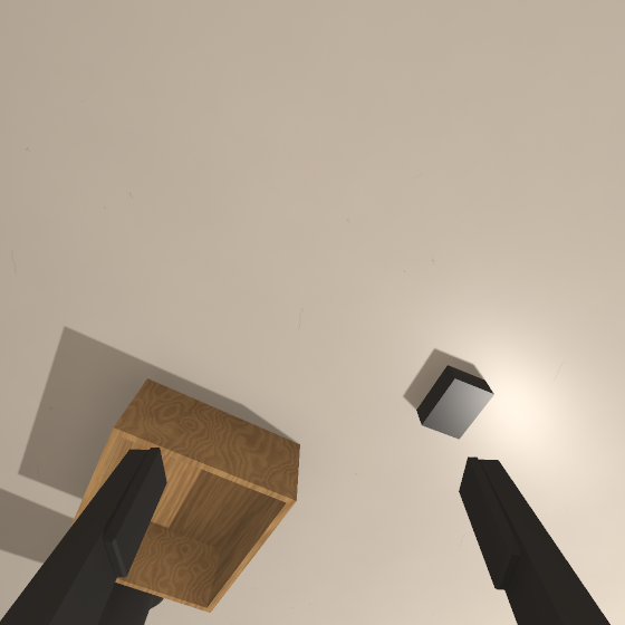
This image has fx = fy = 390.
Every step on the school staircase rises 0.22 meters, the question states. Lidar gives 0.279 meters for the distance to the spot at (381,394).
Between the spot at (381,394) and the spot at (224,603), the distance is 0.291 meters.
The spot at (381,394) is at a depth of 0.279 meters.
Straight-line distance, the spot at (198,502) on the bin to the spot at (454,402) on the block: 0.224 meters.
